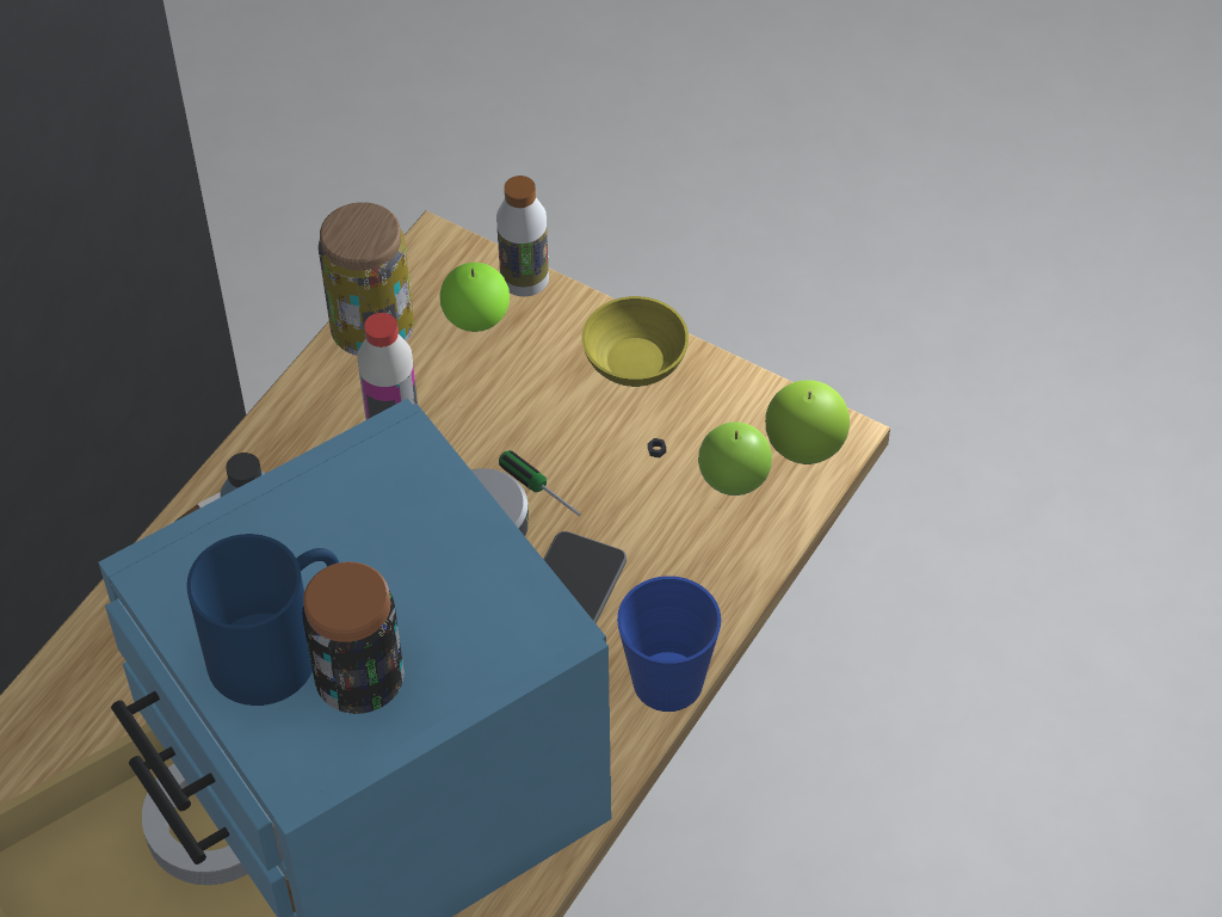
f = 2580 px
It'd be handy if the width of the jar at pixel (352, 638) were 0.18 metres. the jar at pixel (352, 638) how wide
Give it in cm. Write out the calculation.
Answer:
Distance from the camera ≈ 188.7 cm
Opposite edges: (308, 644), (398, 631)
Size in pixels = √((398 − 308)² + (644 − 631)²) = 91 px
Actual size = distance from the camera × size in pixels ÷ focal length = 188.7 × 91 ÷ 2580 = 6.7 cm
